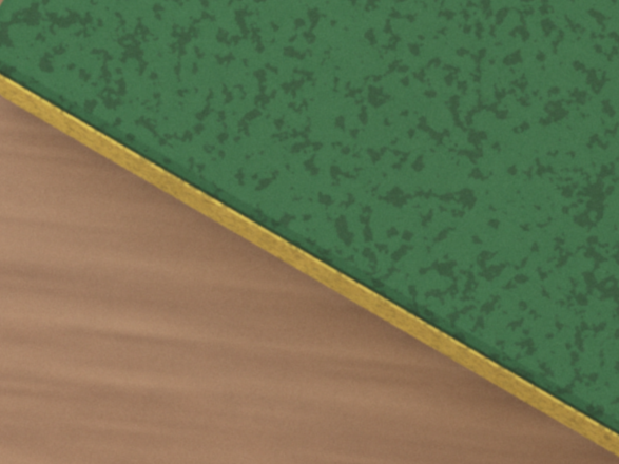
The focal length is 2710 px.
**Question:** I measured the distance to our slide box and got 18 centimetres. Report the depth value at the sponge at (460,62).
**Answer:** roughly 33 centimetres

